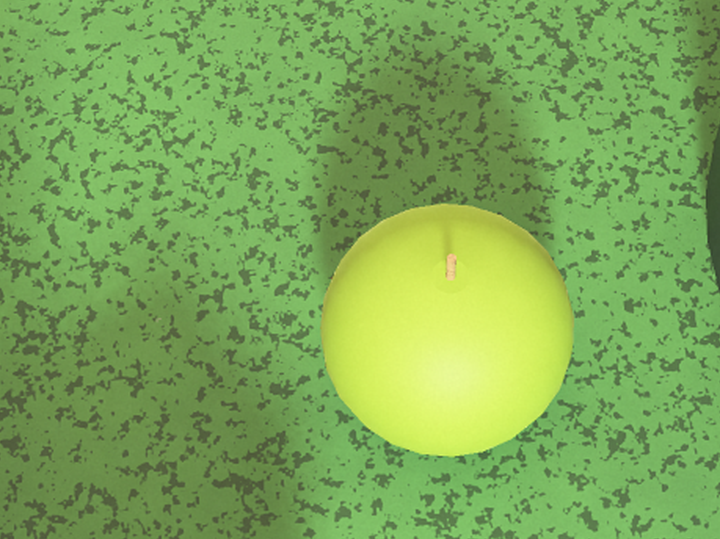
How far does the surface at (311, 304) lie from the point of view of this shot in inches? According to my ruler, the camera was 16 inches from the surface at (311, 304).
16 inches
